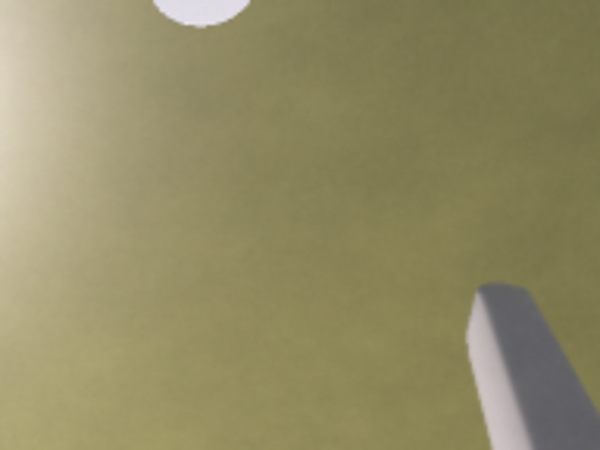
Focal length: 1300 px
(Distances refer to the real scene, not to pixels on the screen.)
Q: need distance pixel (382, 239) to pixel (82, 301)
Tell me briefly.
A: The distance from pixel (382, 239) to pixel (82, 301) is 15.4 cm.
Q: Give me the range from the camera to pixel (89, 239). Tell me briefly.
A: Pixel (89, 239) has a depth from the camera of 62.9 cm.
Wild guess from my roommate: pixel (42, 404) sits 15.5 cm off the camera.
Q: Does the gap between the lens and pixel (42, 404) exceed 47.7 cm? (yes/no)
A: Yes
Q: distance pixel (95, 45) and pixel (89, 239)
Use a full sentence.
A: The segment joining pixel (95, 45) and pixel (89, 239) has a length of 11.6 cm.
